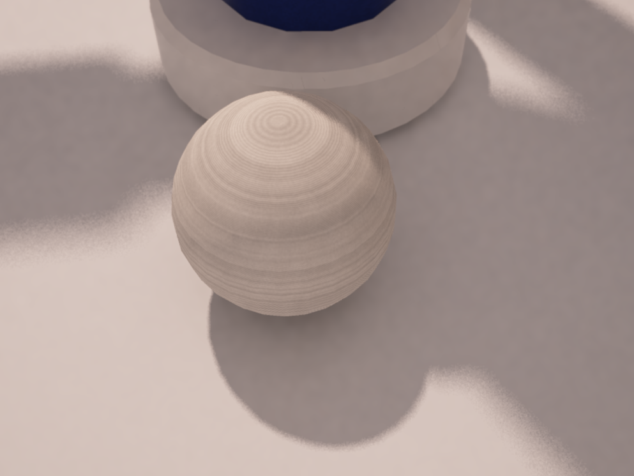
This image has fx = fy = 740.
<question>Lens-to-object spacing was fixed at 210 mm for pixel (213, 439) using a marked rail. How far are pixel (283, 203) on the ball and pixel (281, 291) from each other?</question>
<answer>Approx. 25 mm.</answer>
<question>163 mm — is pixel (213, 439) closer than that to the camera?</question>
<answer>No.</answer>
